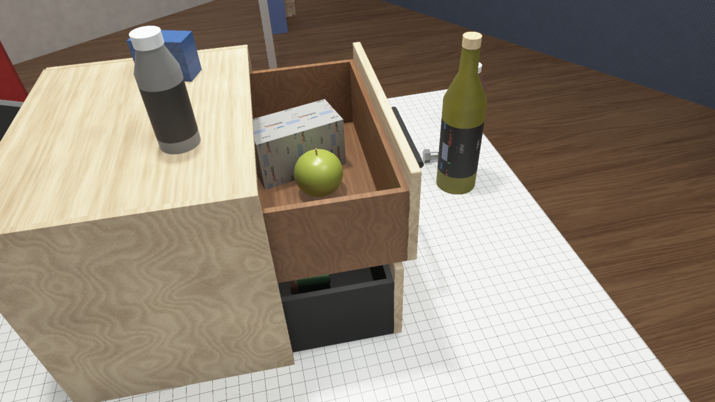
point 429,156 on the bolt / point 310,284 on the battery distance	41 cm.
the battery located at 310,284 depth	78 cm.
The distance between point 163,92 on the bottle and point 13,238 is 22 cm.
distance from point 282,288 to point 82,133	40 cm.
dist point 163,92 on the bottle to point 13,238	22 cm.
